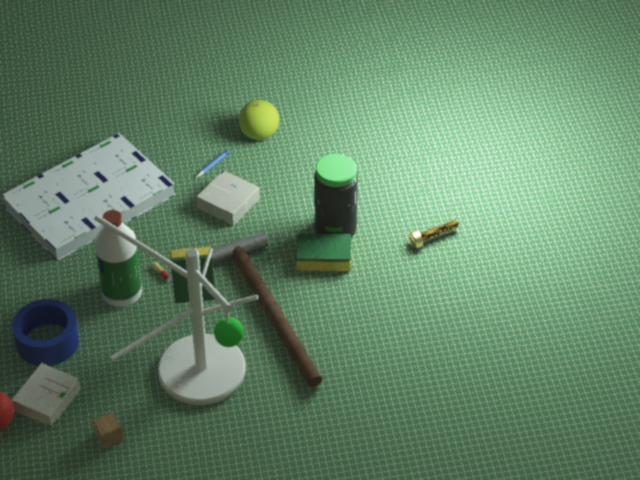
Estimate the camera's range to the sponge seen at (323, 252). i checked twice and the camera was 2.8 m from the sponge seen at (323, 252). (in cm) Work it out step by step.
Depth ≈ 280.0 cm, as given
Answer: 280.0 cm
